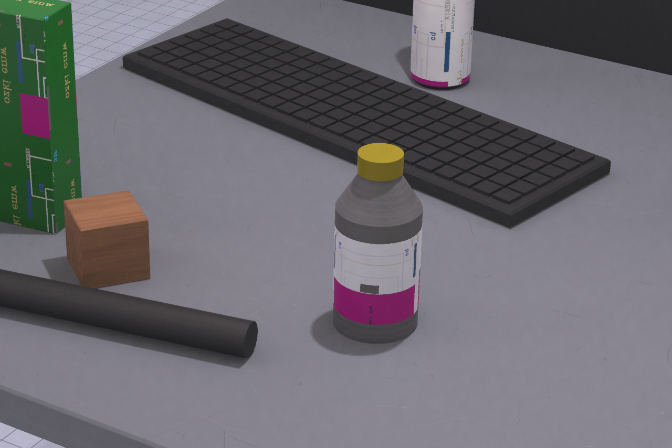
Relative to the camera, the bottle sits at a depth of 1147 mm.
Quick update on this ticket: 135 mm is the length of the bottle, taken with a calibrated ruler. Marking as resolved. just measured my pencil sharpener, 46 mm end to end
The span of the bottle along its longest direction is 135 mm.
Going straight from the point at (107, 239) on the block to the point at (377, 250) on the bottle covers 201 mm.
